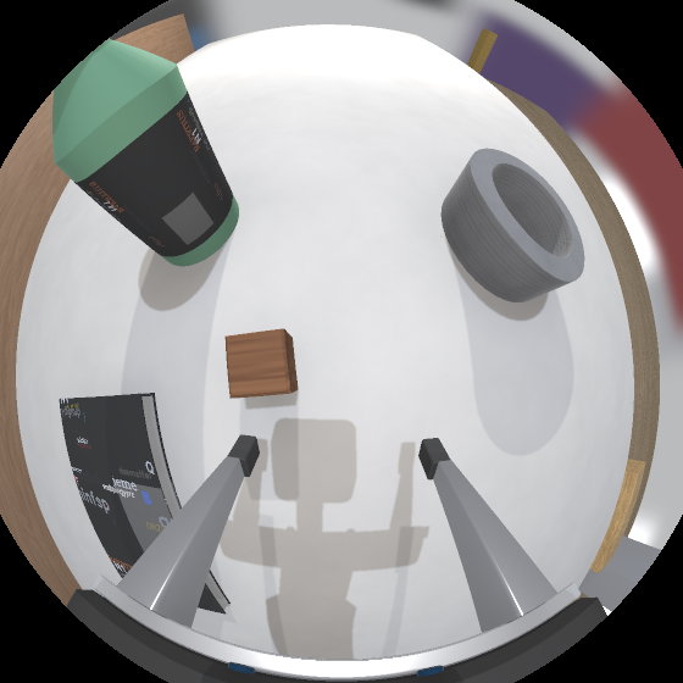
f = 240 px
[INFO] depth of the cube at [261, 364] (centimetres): 9.7
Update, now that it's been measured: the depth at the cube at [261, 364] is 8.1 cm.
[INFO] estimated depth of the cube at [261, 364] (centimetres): 8.1
